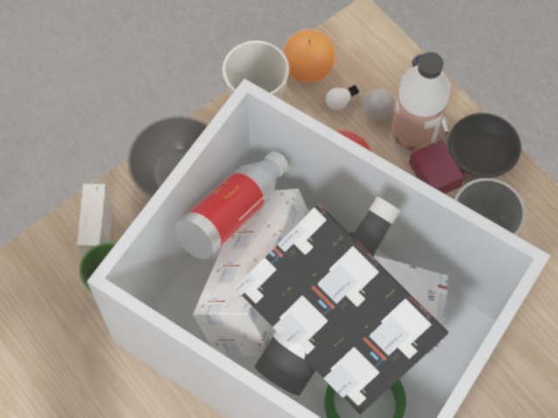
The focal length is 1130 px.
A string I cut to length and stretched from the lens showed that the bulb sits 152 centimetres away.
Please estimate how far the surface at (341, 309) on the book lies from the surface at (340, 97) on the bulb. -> 41 centimetres
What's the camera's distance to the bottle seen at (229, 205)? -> 129 centimetres
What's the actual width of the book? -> 13 centimetres
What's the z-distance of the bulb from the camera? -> 152 centimetres
